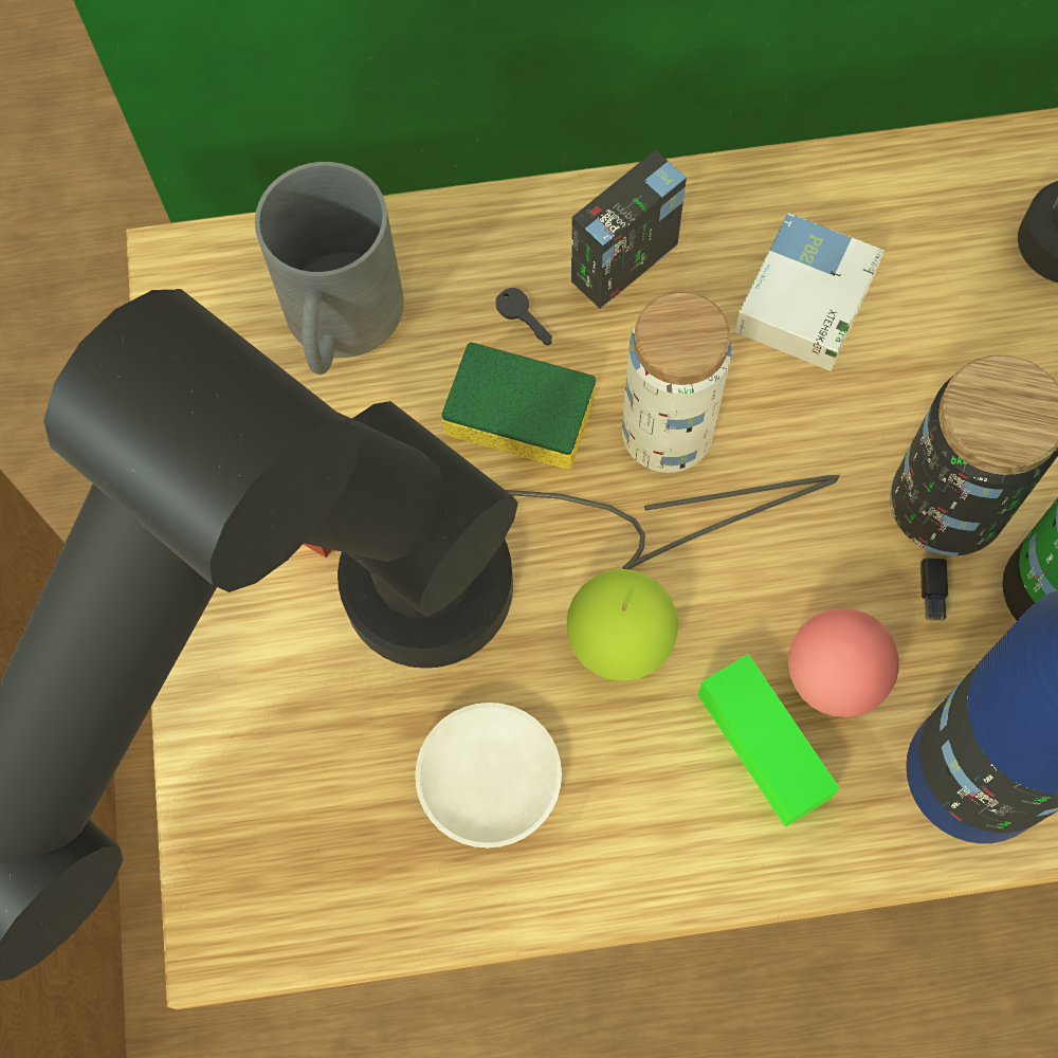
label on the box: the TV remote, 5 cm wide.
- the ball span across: 7 cm.
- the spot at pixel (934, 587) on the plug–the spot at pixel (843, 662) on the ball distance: 11 cm.
